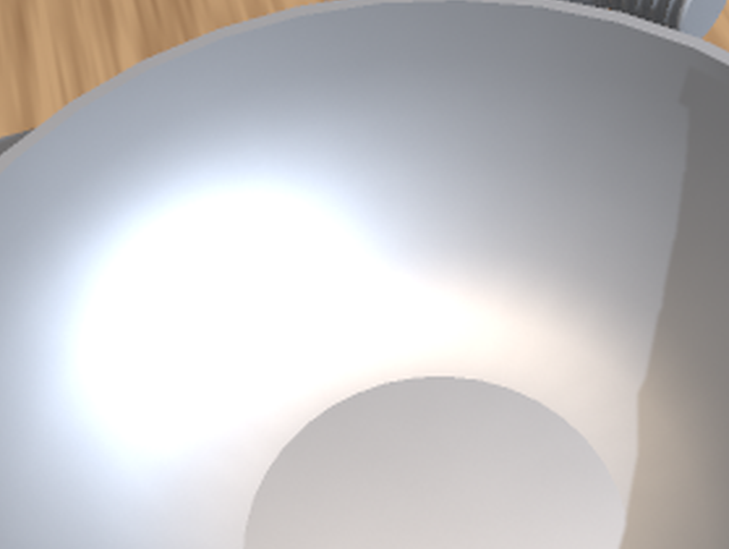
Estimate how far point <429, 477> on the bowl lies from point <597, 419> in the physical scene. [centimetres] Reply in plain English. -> Estimated: 3.7 cm.
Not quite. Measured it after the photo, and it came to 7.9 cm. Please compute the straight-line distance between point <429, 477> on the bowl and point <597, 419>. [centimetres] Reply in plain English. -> From what you told me, 7.9 cm.
